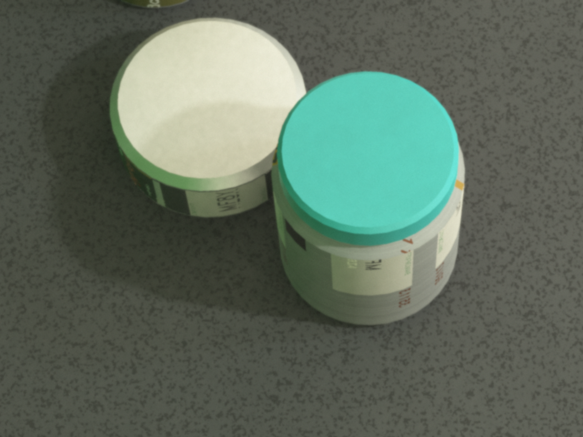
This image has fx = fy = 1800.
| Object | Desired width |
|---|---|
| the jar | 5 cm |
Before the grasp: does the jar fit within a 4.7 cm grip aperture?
Nope

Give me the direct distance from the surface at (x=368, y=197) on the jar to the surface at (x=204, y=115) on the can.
~11.5 cm

